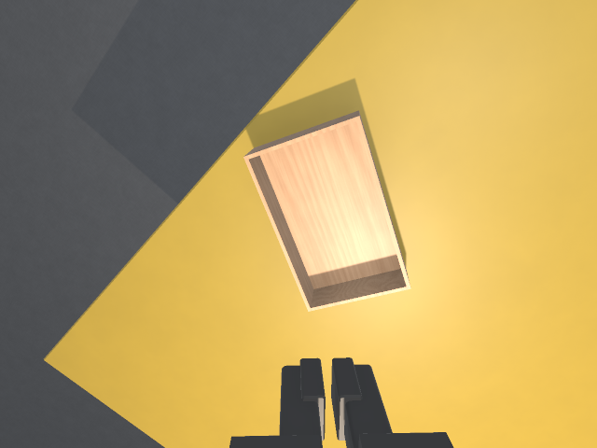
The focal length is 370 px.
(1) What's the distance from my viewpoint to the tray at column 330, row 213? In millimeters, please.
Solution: I'd say 394 millimetres.
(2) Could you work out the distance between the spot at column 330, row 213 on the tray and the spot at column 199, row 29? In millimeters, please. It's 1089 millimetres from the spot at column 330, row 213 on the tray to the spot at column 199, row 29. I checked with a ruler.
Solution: 1089 millimetres, as you mentioned.
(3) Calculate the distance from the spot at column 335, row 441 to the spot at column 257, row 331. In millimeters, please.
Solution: Straight line: 213 millimetres.
